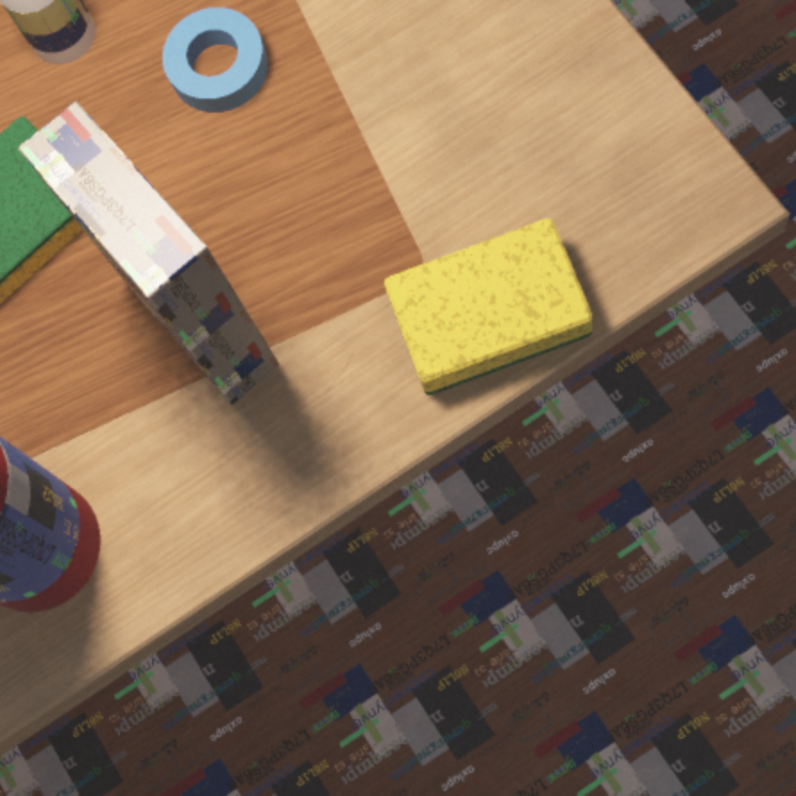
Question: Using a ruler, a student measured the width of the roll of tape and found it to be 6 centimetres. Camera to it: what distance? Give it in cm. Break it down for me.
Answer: Real size = 6.0 cm, as given
Edges: (170, 82), (260, 38)
Size in the image = sqrt((260 - 170)^2 + (82 - 38)^2) = 100 px
Focal length ≈ 1560 px
Distance = focal length * real size / size in the image = 1560 * 6.0 / 100 = 93.6 cm
